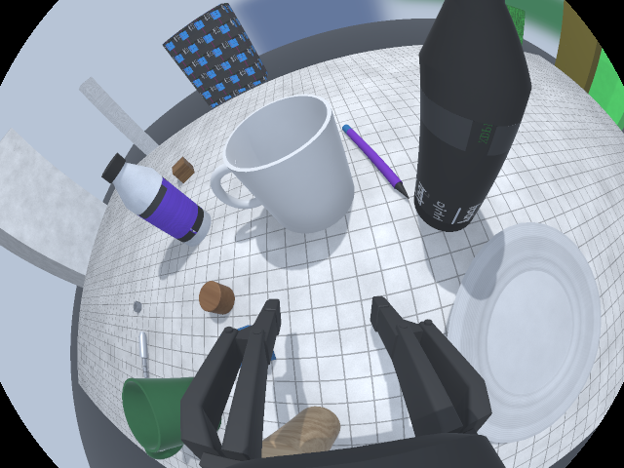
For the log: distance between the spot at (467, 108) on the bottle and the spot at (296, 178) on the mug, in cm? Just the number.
10.9

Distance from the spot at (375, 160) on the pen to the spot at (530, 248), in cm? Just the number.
17.6

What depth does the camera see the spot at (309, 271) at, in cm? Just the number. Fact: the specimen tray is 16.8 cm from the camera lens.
18.9

